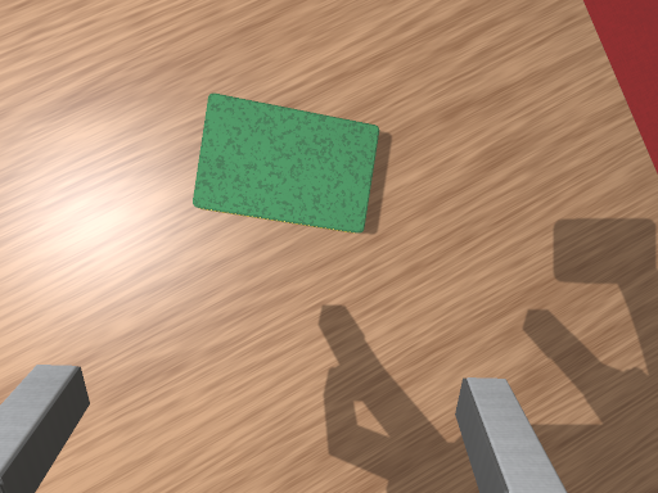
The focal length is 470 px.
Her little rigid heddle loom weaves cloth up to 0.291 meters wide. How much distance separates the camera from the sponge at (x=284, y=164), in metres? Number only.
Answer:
0.257
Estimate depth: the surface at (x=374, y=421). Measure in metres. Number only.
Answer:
0.3
